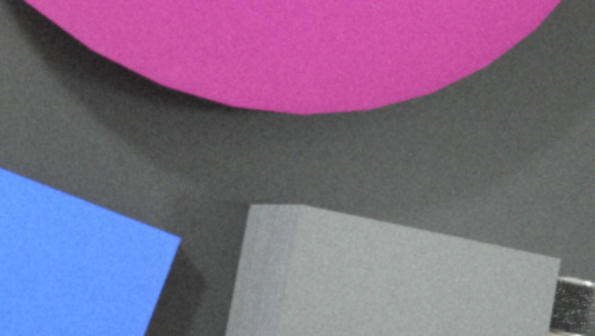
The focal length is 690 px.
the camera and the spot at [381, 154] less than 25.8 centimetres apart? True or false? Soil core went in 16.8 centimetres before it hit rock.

true

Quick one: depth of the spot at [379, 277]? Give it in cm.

13.9 centimetres

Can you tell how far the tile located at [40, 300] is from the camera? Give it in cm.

13.9 centimetres

